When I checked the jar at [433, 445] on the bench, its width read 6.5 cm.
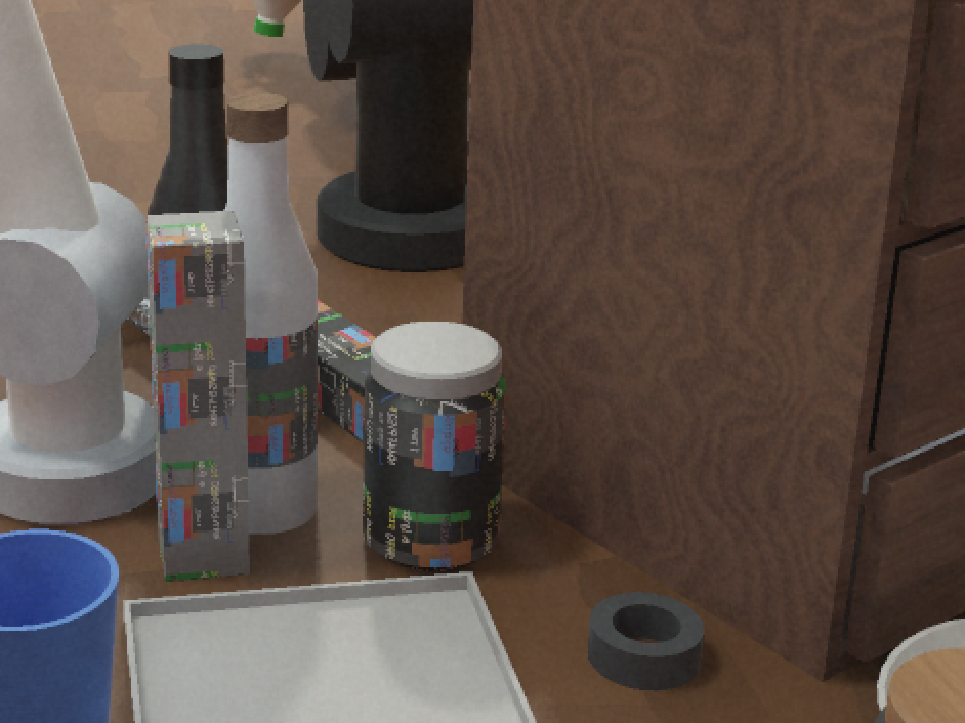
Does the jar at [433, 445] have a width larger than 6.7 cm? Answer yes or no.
no
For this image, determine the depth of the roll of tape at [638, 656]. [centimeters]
76.8 cm
